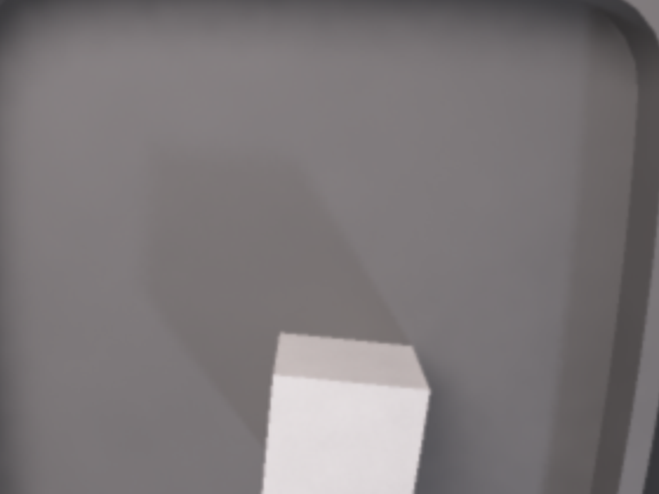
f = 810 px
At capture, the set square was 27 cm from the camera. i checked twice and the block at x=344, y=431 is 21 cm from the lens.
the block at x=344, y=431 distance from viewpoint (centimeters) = 21
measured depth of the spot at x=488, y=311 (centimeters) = 24.8
